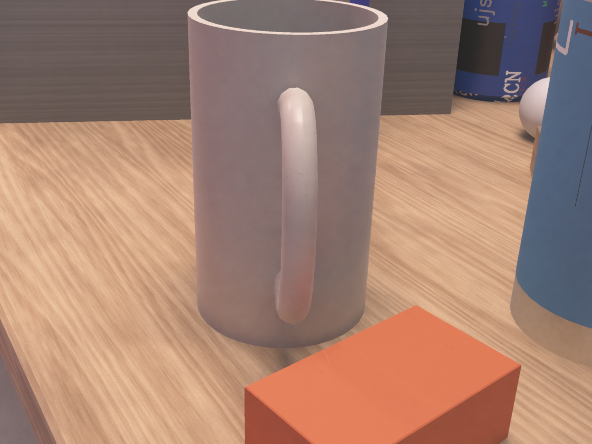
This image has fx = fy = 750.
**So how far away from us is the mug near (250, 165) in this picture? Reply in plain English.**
23.6 cm from the camera.

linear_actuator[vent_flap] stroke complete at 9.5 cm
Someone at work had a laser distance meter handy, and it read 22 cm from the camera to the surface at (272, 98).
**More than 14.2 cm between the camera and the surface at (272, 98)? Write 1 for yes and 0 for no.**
1

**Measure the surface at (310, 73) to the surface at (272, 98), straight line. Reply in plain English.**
I get 1.3 cm.

